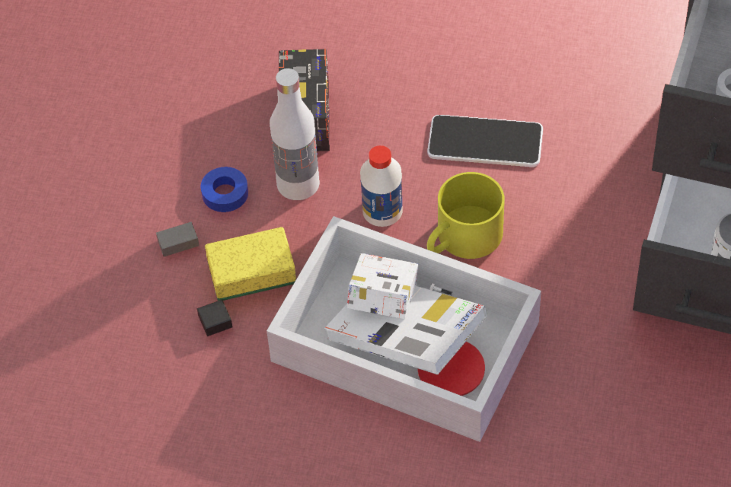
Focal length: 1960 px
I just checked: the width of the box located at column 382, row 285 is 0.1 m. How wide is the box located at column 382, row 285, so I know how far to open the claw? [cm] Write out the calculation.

Physical size = 10.0 cm (as stated)
There's nothing to calculate: the width is 10.0 cm.
